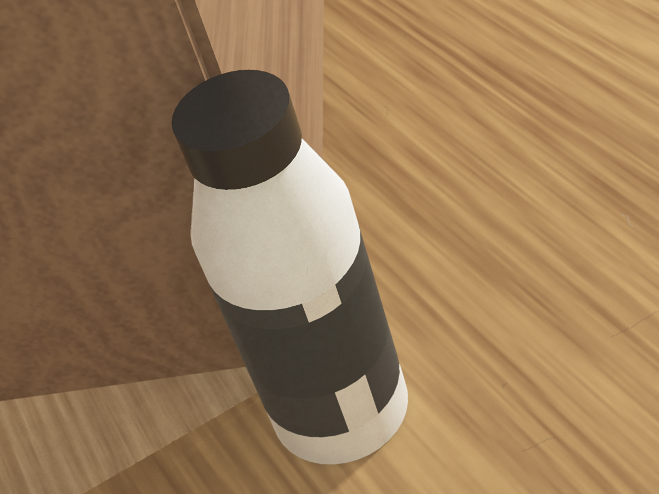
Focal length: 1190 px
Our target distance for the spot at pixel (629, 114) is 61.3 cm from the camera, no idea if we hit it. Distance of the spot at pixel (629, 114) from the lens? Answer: ~44.3 cm
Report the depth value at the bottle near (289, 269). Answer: ~30.3 cm
